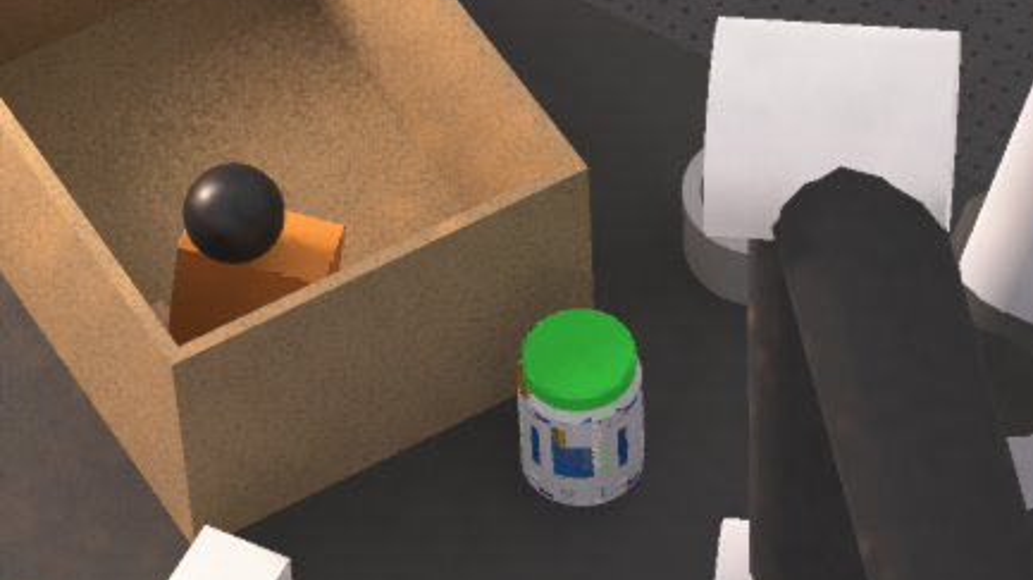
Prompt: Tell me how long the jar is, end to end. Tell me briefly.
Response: 0.4 feet or so.

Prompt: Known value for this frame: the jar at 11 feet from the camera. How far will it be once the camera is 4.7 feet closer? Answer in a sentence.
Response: Going by the figure you gave, it's 6.3 feet.

